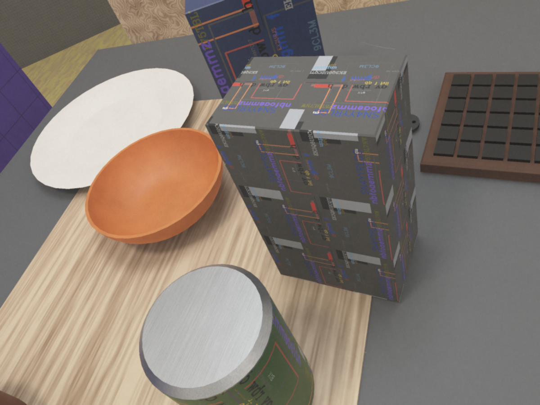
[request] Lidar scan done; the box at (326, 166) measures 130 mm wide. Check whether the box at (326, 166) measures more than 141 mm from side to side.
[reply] no
